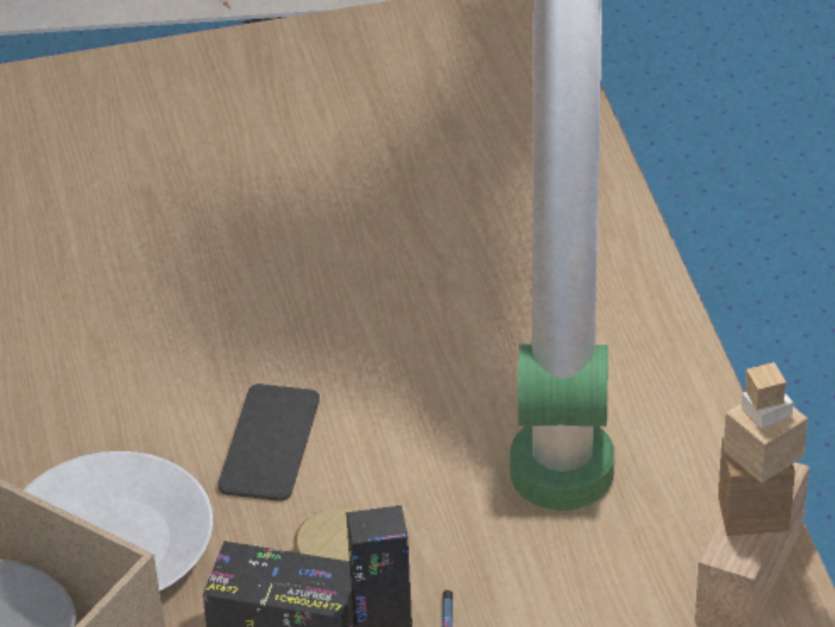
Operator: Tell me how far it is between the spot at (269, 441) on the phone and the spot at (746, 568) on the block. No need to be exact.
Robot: Roughly 0.5 meters in a straight line.
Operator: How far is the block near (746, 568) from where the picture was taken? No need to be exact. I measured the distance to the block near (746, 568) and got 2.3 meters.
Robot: Based on your figure, 2.3 meters.
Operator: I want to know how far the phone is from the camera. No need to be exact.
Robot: 2.5 meters.
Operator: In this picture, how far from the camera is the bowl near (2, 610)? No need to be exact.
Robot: The camera is 2.2 meters from the bowl near (2, 610).
